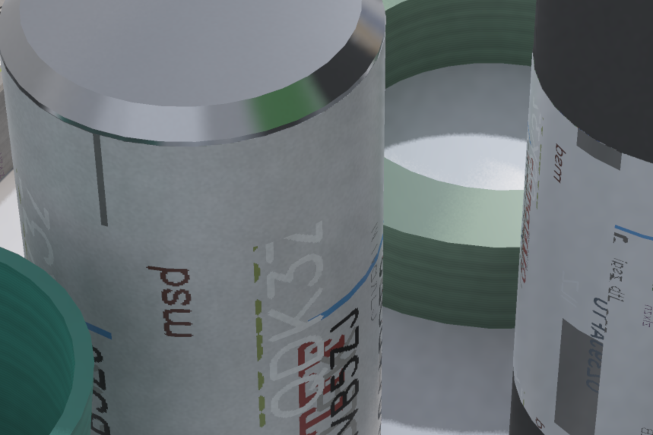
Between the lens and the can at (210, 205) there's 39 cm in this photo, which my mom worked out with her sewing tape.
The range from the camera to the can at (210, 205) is 39 cm.
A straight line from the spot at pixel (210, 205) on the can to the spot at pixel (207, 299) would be 2 cm long.
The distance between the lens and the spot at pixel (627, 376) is 41 cm.
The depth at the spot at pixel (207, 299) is 40 cm.
